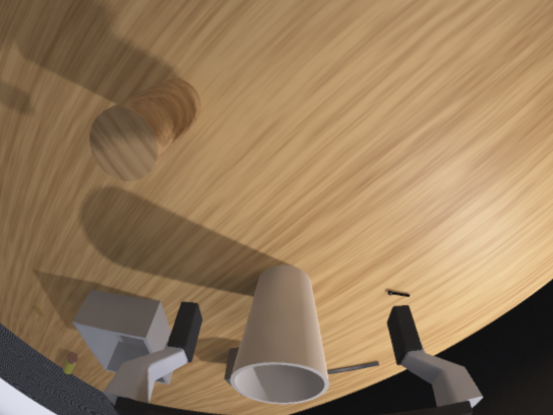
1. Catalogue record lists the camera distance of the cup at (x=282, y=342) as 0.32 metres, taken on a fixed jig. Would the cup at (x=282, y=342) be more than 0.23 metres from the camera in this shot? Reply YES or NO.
YES.
